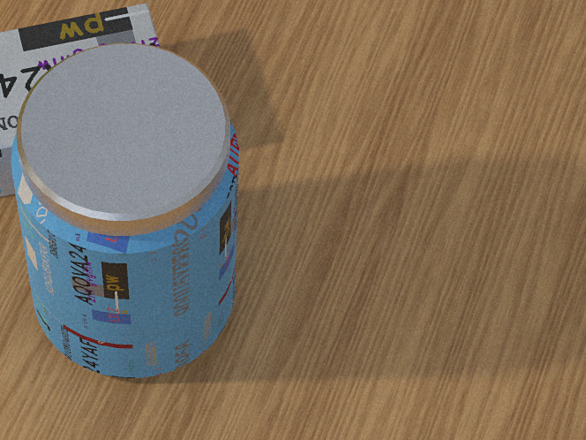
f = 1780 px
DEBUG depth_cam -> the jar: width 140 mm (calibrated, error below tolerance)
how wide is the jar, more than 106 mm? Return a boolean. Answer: True
